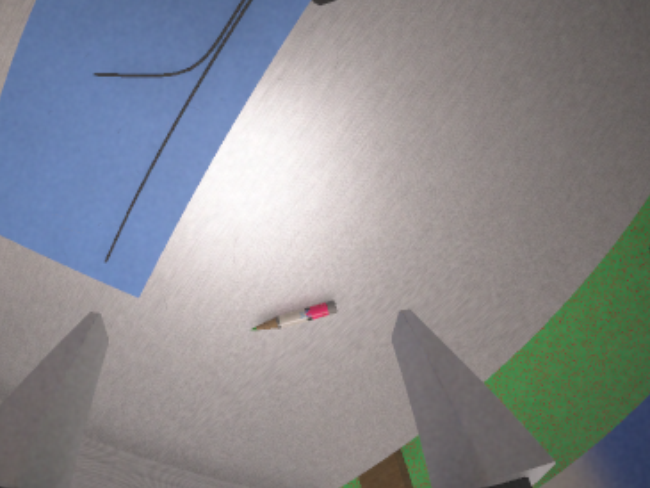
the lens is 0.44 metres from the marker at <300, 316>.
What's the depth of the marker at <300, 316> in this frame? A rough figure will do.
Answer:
0.44 metres
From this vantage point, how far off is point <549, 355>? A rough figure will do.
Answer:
1.87 metres
